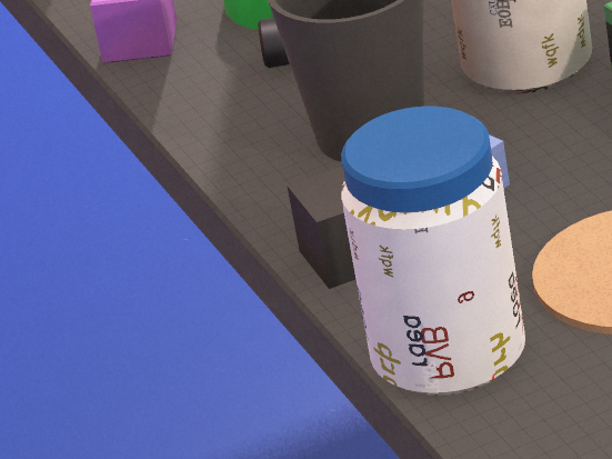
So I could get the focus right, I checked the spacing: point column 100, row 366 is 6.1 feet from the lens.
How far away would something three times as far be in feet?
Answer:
That comes to 18.3 feet.
